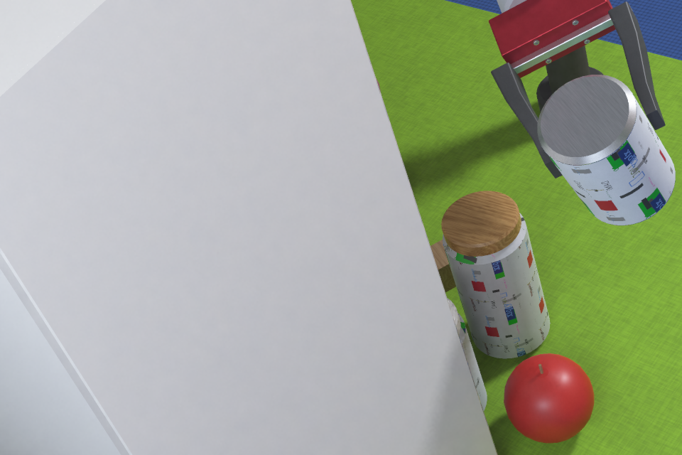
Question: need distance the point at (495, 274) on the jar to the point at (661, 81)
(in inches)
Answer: 16.1 in

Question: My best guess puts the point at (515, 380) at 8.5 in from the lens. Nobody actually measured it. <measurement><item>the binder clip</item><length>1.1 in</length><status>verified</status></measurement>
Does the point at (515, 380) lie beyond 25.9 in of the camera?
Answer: yes

